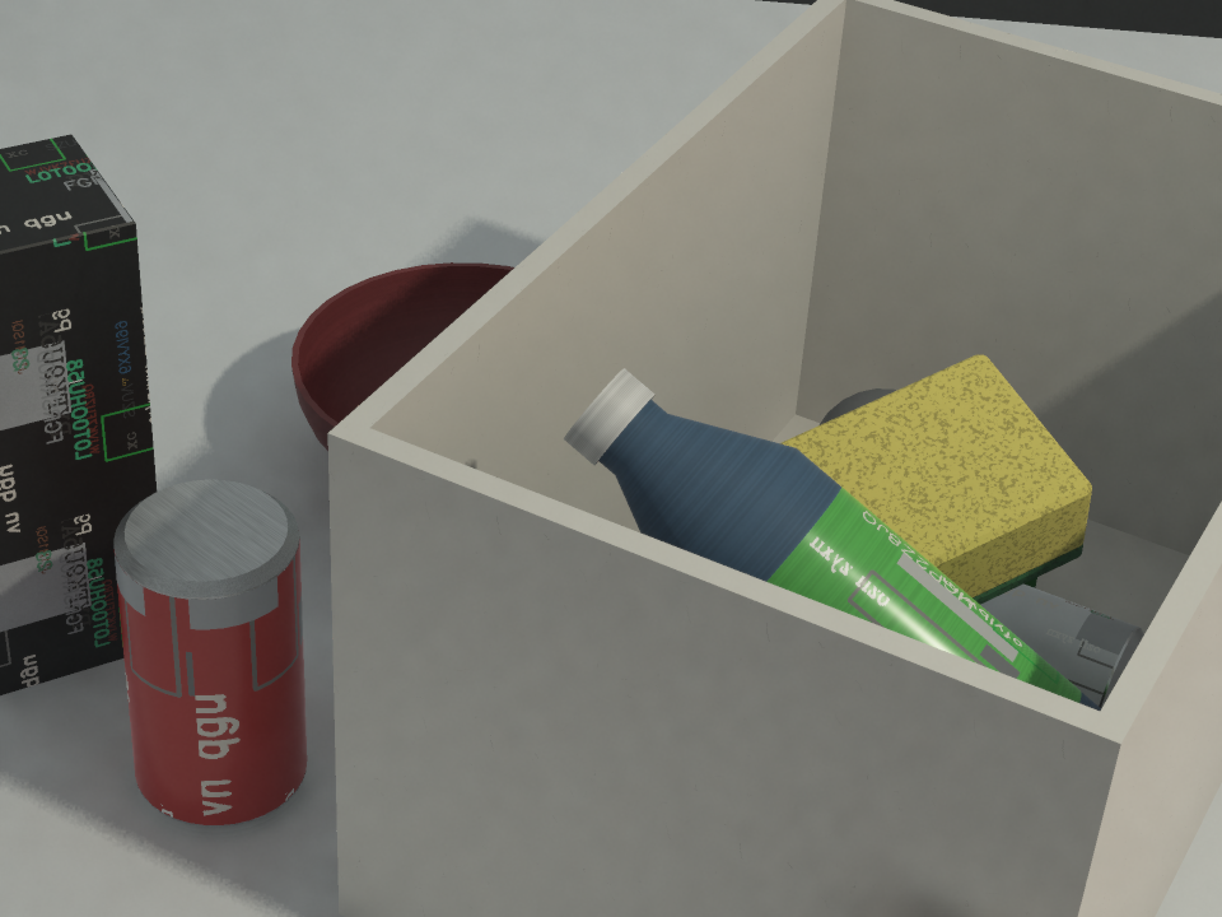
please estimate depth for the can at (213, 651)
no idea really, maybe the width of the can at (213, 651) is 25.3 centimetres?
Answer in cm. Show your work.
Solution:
True size ≈ 6.5 cm
Edges: (124, 656), (303, 650)
Size in pixels = √((303 - 124)² + (656 - 650)²) = 179 px
Focal length ≈ 2400 px
Depth = focal length · true size / size in pixels = 2400 · 6.5 / 179 = 87.2 cm
